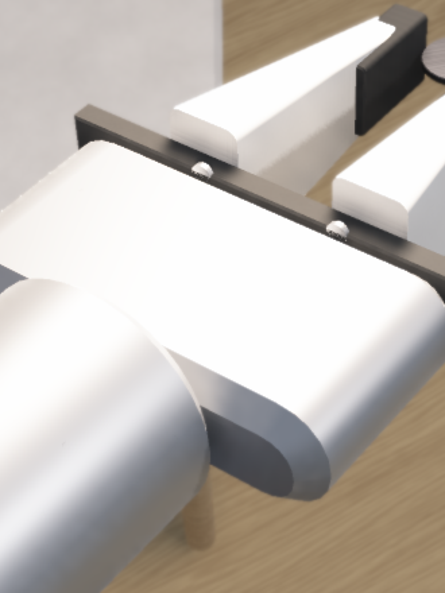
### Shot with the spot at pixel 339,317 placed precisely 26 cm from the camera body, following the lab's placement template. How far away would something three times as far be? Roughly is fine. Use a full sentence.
Going by the figure you gave, it's 78 cm.

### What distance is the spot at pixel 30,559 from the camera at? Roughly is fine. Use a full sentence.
The range from the camera to the spot at pixel 30,559 is 23 cm.

